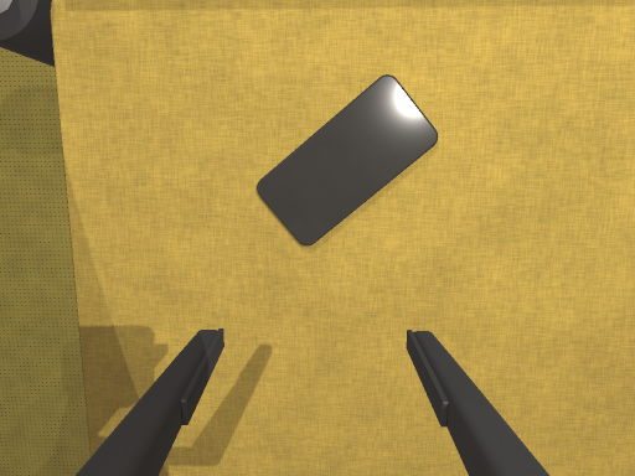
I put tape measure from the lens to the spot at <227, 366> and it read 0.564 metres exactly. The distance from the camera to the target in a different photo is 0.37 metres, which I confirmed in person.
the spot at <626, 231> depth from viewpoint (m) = 0.52
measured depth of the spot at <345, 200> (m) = 0.514
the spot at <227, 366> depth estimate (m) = 0.564
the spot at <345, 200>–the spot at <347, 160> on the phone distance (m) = 0.047
